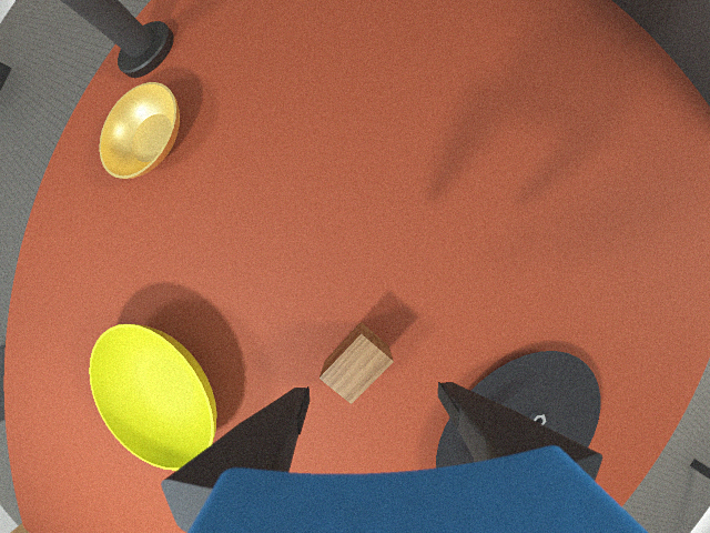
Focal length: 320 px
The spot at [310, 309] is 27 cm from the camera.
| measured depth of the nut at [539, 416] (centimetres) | 25.8 |
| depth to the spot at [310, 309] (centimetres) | 27 |
